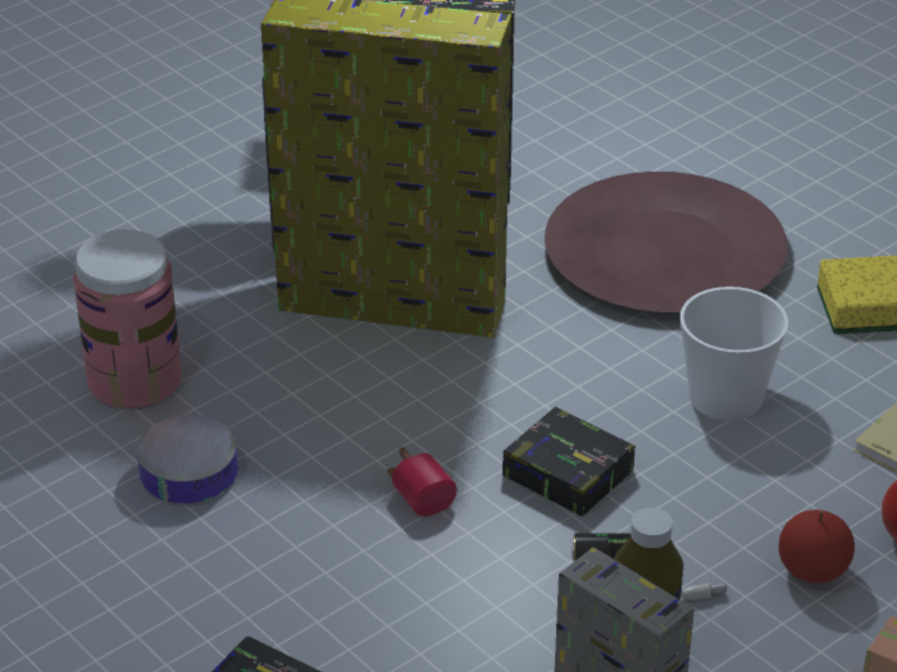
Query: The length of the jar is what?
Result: 0.16 meters
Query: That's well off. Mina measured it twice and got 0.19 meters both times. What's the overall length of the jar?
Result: 0.19 meters
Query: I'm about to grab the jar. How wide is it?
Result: 0.1 meters
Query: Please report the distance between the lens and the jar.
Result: 2.31 meters
